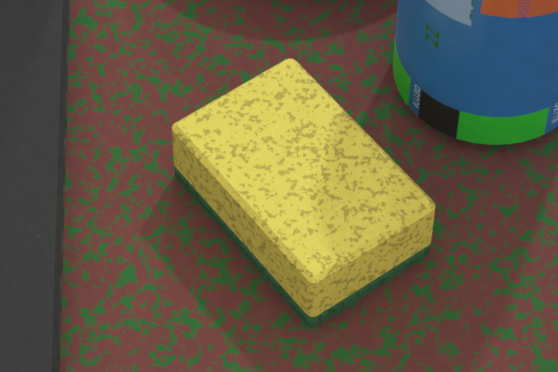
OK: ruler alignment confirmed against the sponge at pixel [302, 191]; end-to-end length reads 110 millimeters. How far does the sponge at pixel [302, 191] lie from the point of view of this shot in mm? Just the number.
841
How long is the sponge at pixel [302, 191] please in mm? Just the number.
110
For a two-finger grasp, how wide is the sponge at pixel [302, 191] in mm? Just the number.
76
